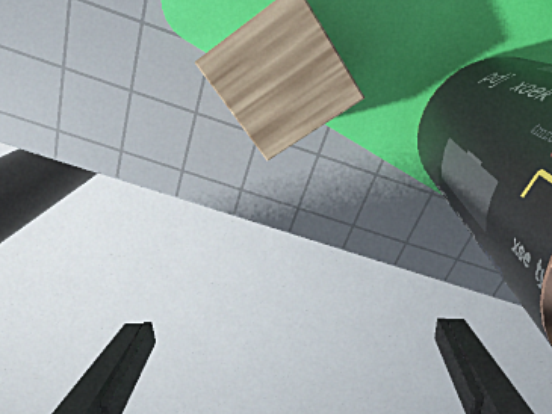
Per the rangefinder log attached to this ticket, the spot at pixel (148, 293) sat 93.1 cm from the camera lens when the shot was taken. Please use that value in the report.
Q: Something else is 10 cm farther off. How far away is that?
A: It works out to 103.1 cm.
